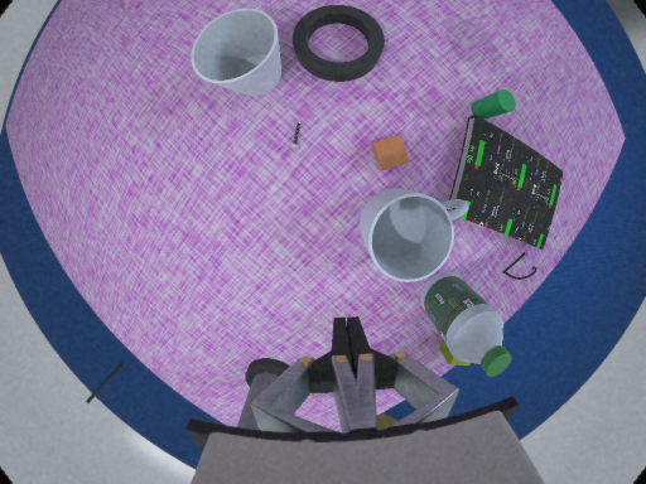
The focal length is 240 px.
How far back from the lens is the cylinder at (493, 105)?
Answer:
202 millimetres
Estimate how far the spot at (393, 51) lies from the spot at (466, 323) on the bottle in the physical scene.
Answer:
331 millimetres
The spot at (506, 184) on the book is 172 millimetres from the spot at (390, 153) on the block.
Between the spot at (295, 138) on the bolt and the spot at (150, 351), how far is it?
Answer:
489 millimetres
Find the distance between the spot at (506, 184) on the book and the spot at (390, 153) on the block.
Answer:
172 millimetres
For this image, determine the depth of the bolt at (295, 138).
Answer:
267 millimetres
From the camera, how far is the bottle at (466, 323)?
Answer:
210 millimetres
